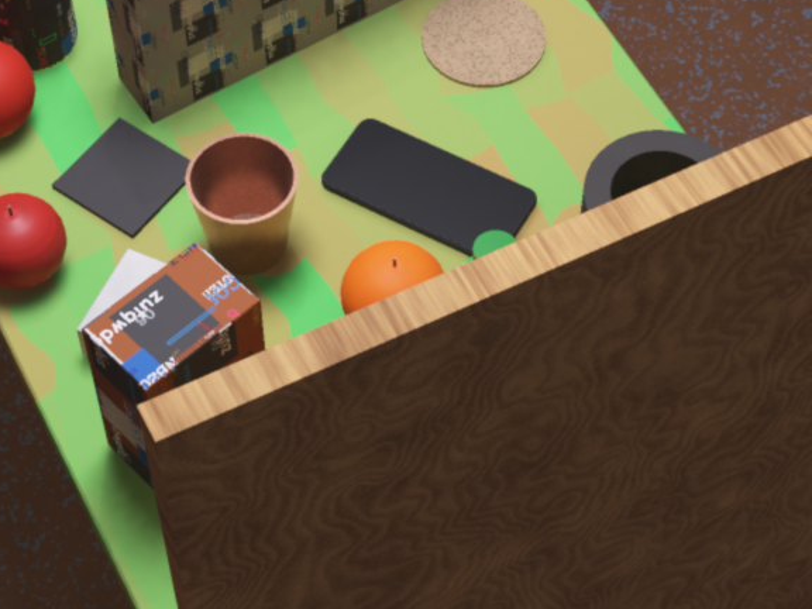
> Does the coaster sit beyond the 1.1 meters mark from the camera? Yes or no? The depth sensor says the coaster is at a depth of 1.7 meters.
yes
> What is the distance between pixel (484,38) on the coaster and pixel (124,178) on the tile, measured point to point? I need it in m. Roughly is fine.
0.3 meters
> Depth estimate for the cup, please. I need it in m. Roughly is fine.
1.6 meters
